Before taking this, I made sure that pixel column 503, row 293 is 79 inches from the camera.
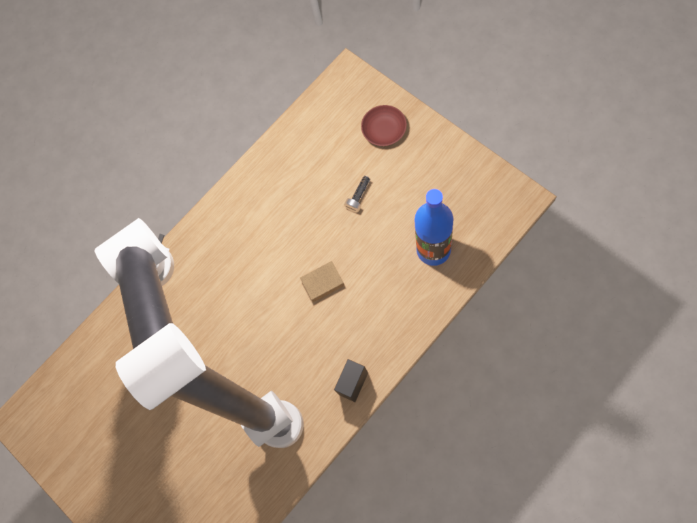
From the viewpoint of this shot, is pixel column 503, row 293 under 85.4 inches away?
yes
